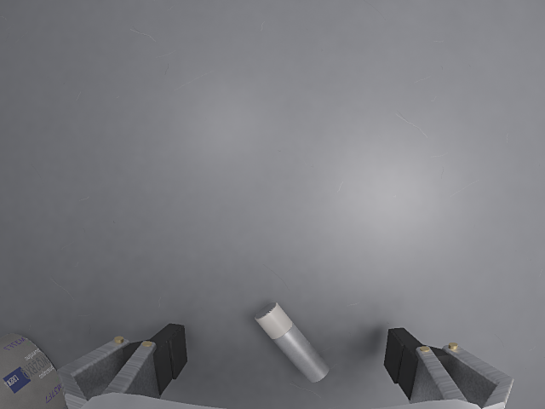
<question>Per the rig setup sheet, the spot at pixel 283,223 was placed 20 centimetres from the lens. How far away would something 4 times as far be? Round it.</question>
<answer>80 centimetres</answer>
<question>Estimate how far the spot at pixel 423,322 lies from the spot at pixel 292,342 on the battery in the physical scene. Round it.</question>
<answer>10 centimetres</answer>
